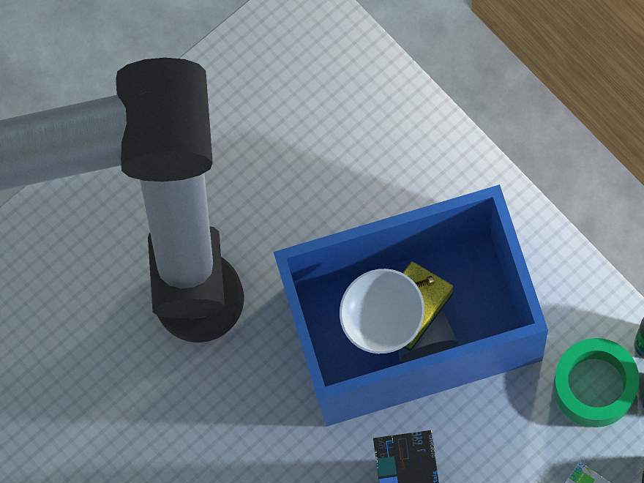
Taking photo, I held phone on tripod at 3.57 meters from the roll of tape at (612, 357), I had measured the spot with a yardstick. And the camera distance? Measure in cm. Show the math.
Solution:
Depth = 357.0 cm, as given
Answer: 357.0 cm
